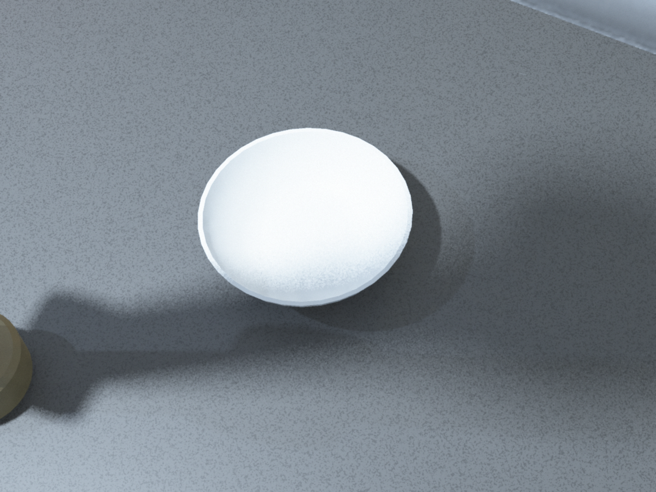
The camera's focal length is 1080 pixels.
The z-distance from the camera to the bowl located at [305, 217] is 76.9 cm.
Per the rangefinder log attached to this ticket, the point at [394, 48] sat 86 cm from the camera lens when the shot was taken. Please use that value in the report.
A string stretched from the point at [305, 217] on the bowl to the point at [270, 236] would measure 2.9 cm.
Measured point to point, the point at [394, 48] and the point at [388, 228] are 18.4 cm apart.
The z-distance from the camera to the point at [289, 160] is 78.1 cm.
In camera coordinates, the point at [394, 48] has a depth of 86 cm.
